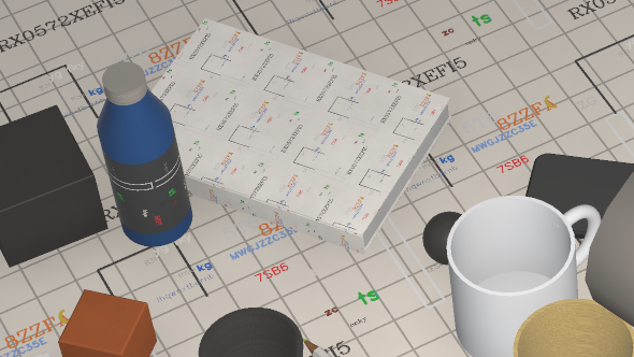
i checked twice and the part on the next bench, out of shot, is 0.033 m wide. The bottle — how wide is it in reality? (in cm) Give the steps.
Depth ~ 200.6 cm
Opposite edges: (106, 162), (177, 145)
Size in pixels = sqrt((177 - 106)**2 + (162 - 145)**2) = 73 px
Focal length ~ 2780 px
Actual size = depth * size in pixels / focal length = 200.6 * 73 / 2780 = 5.3 cm
